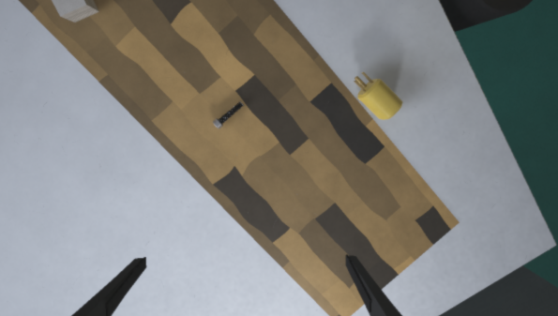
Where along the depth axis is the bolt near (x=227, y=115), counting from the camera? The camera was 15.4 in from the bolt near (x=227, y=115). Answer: 15.4 in
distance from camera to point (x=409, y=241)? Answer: 17.4 in
